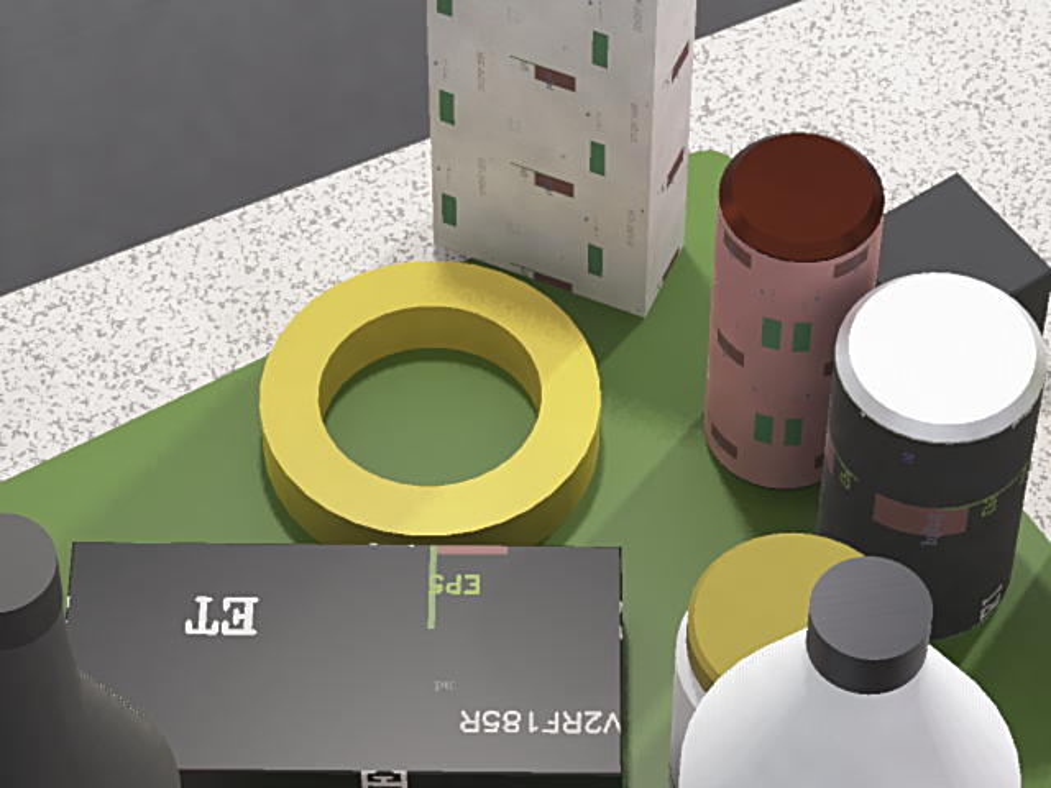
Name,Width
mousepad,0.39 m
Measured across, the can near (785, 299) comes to 0.05 m.
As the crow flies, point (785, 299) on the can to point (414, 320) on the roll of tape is 0.17 m.
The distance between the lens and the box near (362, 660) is 1.31 m.
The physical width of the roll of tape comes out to 0.11 m.
